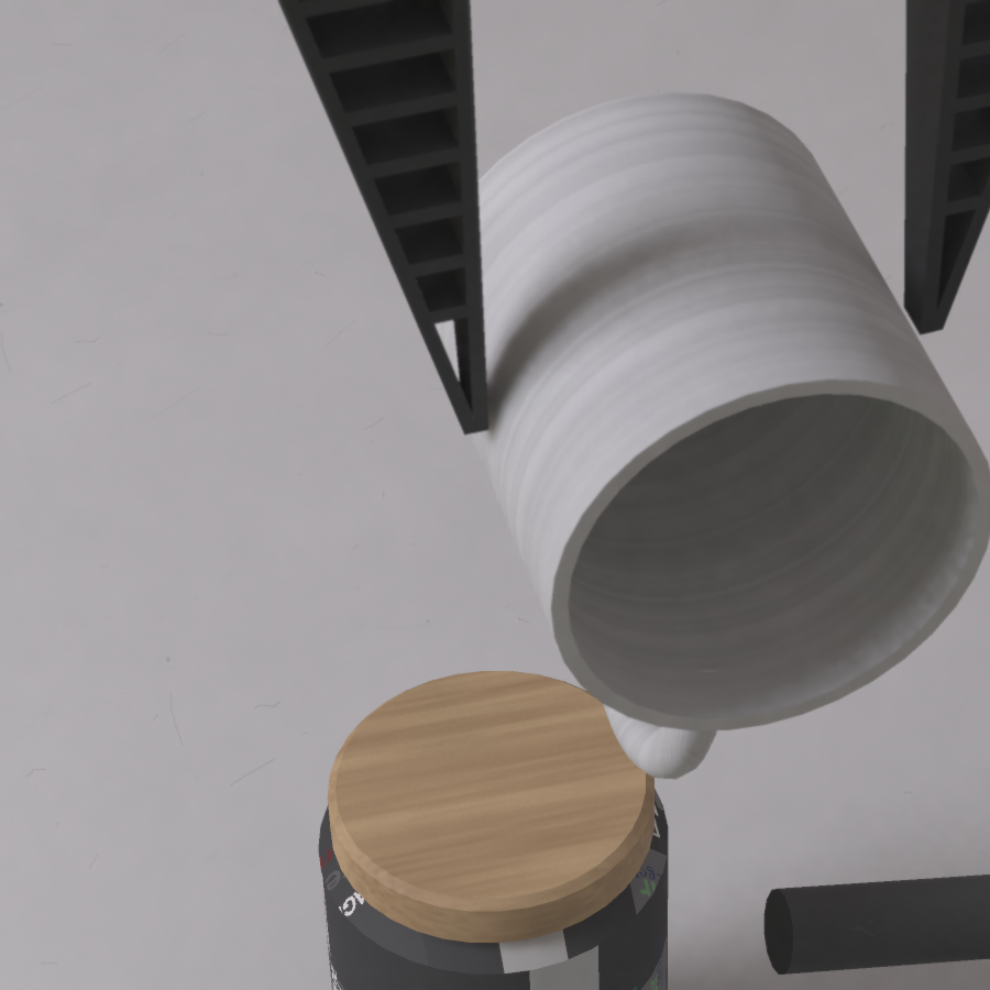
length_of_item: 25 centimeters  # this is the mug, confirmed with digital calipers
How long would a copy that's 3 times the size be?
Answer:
That comes to 75 centimeters.
